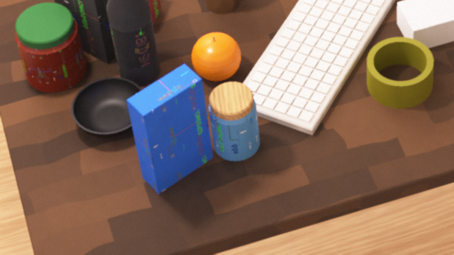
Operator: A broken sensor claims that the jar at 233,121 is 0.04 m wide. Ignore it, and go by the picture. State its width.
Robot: 0.06 m
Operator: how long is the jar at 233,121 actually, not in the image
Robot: 0.11 m
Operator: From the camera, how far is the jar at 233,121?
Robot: 1.87 m
